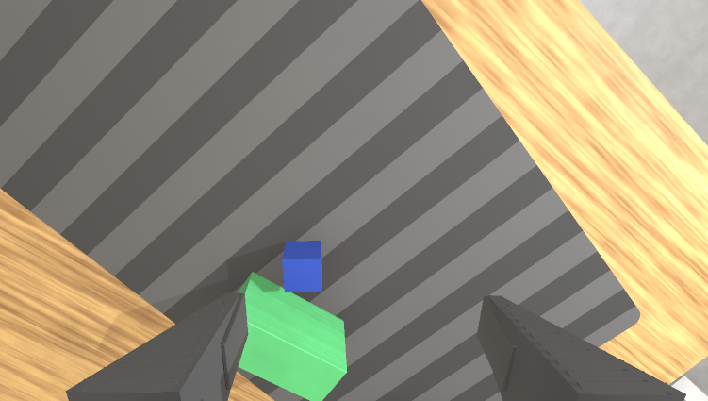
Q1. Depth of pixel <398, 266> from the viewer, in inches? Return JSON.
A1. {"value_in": 12}

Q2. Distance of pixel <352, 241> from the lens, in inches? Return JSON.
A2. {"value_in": 11}

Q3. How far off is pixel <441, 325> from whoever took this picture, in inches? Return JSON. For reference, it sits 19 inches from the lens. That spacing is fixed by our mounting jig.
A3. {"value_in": 19}

